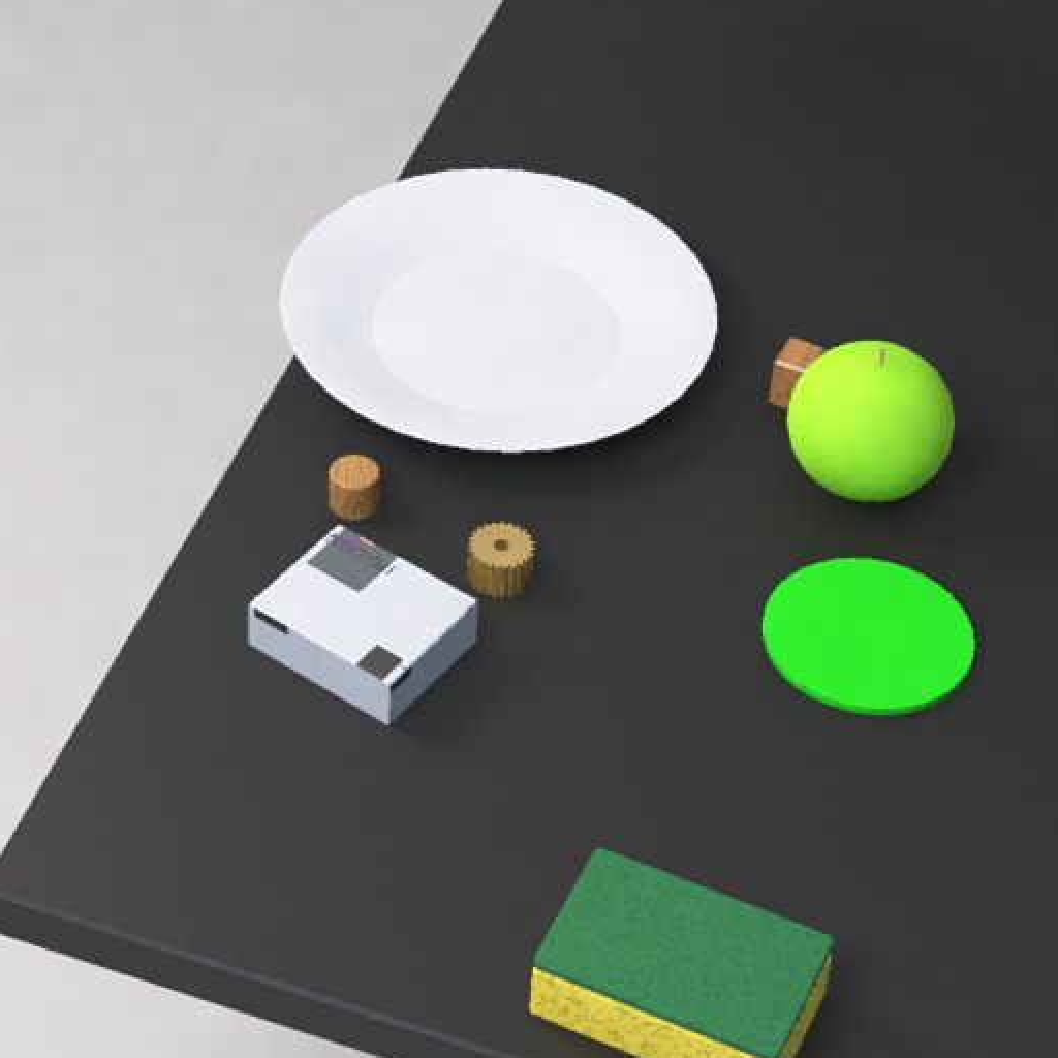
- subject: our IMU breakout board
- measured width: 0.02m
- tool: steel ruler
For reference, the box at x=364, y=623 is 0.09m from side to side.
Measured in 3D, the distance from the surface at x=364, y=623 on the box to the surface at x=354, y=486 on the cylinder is 0.1m.
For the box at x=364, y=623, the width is 0.09m.
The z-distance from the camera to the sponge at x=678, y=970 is 1.4m.
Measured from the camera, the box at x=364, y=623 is 1.57m away.
